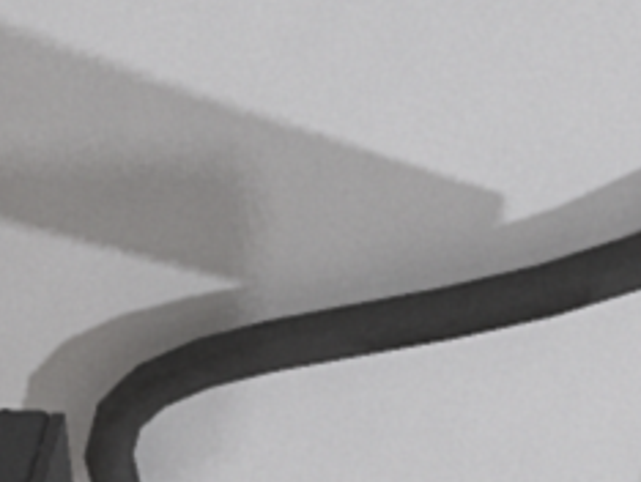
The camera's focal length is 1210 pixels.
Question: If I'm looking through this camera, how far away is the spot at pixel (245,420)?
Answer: about 15.9 centimeters

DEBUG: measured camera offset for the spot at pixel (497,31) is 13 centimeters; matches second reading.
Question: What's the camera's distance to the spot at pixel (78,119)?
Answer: about 13.8 centimeters

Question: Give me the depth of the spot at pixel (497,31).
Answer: 13 centimeters

